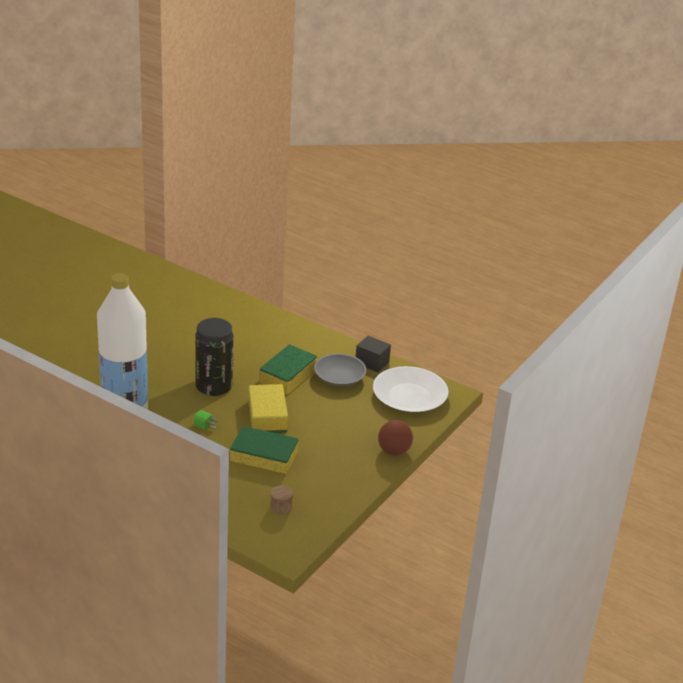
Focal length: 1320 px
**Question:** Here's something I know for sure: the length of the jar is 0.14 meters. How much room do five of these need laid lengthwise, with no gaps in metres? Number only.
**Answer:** 0.7

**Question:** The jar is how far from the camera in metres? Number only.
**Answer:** 2.3

